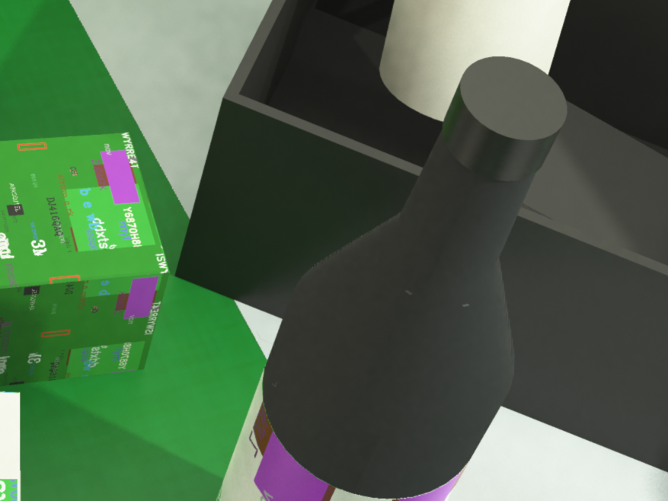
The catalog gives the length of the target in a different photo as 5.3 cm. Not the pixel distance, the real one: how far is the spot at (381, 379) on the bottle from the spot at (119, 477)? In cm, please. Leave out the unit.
22.4
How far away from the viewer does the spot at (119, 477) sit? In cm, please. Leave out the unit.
70.5
